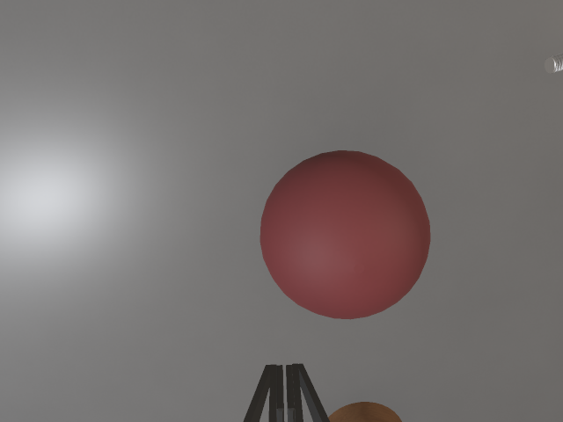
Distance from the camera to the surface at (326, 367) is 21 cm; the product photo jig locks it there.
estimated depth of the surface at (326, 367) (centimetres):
21
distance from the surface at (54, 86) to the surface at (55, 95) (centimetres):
0.4
